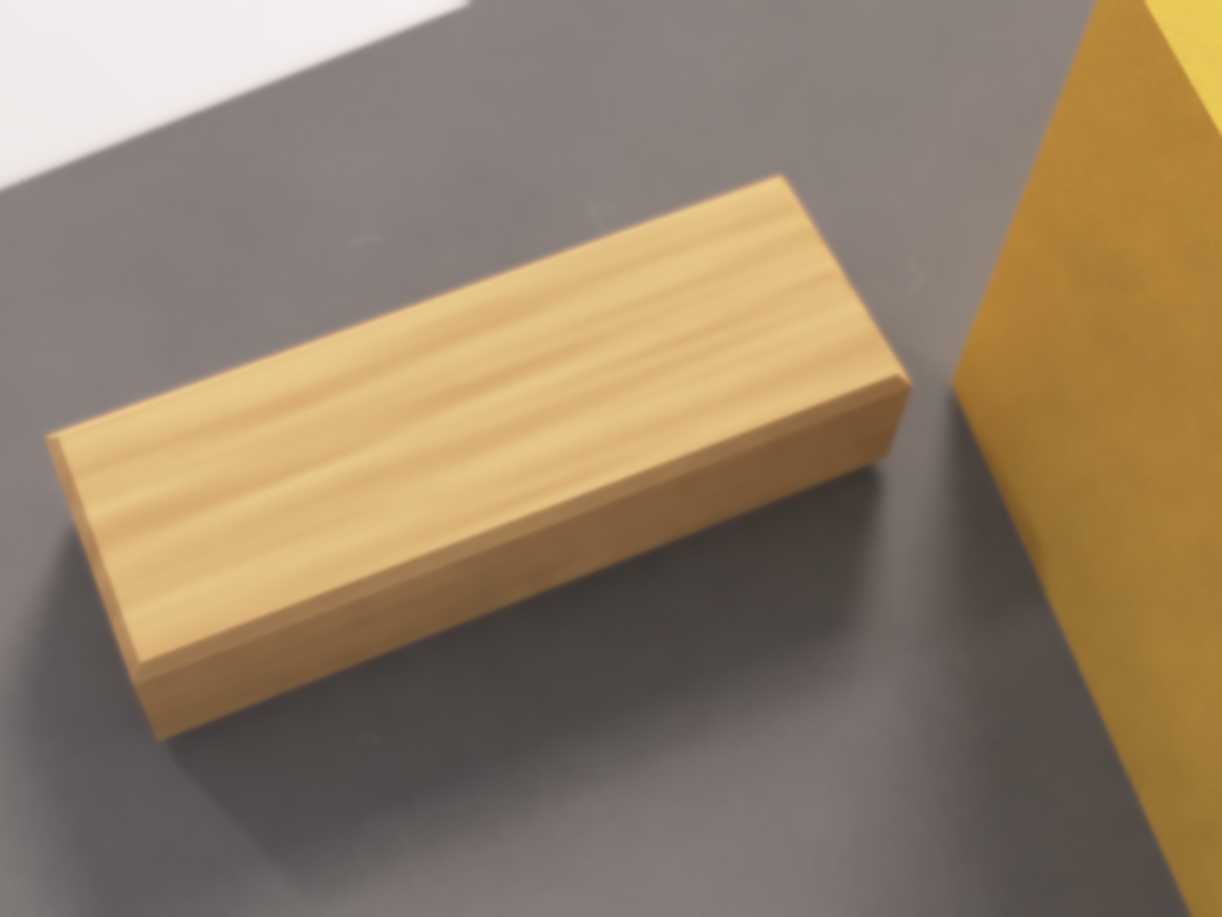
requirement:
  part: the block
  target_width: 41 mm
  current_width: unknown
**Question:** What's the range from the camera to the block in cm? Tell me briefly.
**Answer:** Roughly 21.4 cm.

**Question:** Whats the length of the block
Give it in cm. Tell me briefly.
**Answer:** It's 9.2 cm long.

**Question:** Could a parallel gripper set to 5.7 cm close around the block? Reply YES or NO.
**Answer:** YES

